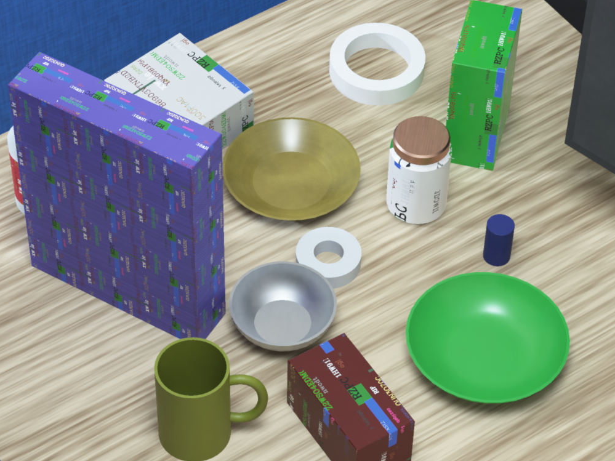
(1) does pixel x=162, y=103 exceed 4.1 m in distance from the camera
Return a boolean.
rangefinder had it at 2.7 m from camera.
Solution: false
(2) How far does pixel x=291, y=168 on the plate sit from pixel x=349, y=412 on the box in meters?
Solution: 0.5 m
